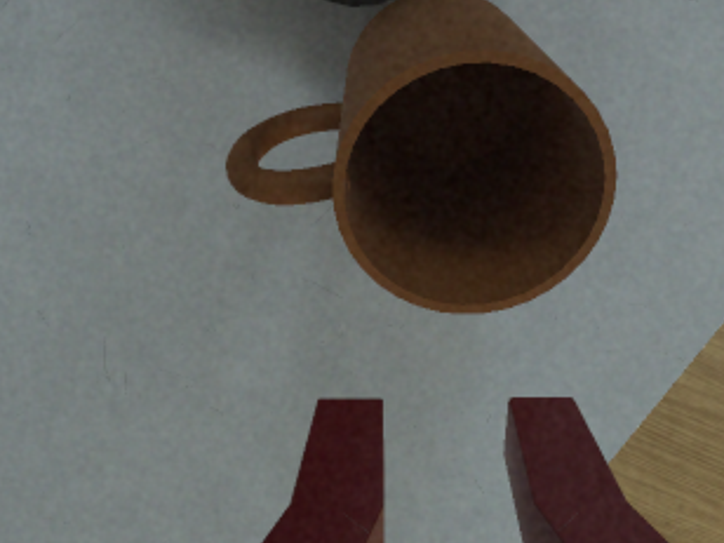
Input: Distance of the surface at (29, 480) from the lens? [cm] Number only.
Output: 38.7
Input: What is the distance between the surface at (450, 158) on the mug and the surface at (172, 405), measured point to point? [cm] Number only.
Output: 18
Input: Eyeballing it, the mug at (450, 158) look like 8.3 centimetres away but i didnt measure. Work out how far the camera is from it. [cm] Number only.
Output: 29.7
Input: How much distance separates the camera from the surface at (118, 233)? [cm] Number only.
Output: 32
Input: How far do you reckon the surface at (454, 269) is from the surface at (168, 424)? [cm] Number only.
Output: 20.4
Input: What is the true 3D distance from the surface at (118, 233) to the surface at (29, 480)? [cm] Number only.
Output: 15.2
